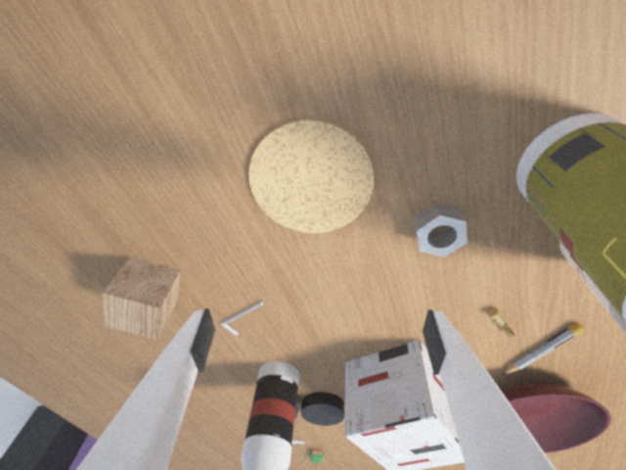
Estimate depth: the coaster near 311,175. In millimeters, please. 234 millimetres.
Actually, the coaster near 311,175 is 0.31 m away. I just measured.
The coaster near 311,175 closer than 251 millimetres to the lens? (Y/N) N.
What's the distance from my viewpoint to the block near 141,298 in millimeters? 358 millimetres.
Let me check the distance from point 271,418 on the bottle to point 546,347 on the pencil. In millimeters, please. 350 millimetres.
